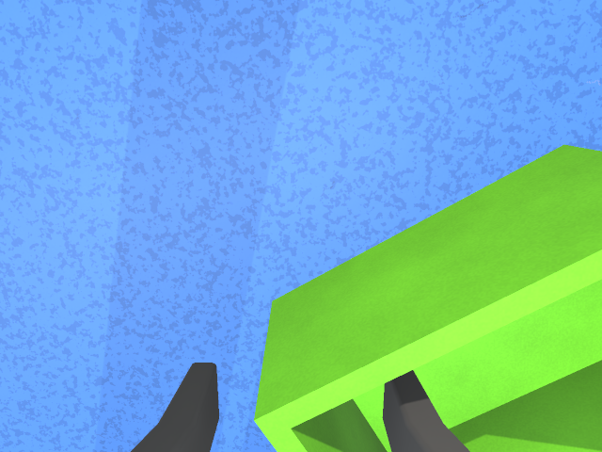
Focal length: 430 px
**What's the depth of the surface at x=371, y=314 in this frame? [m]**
0.11 m

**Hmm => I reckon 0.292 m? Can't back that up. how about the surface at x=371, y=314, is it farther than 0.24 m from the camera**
Nope

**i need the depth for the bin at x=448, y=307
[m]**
0.096 m

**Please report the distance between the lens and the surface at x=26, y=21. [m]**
0.129 m

